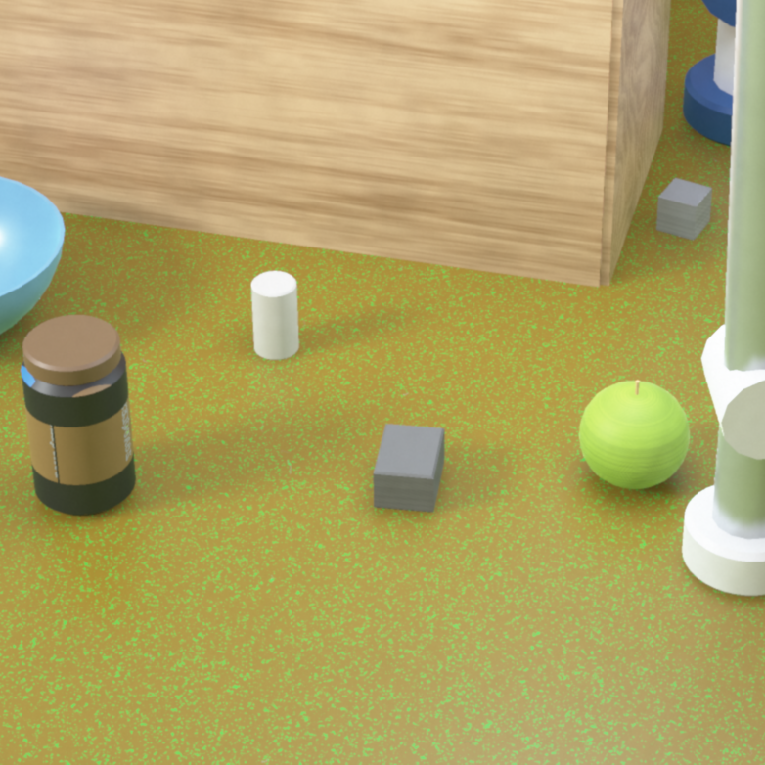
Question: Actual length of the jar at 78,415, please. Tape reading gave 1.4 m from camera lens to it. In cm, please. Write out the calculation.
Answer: Distance from the camera ≈ 140.0 cm (your figure)
Edge pixels: (69, 315), (86, 515)
Size in the image = sqrt((86 - 69)^2 + (515 - 315)^2) = 201 px
Focal length ≈ 2430 px
Real size = distance from the camera * size in the image / focal length = 140.0 * 201 / 2430 = 11.6 cm
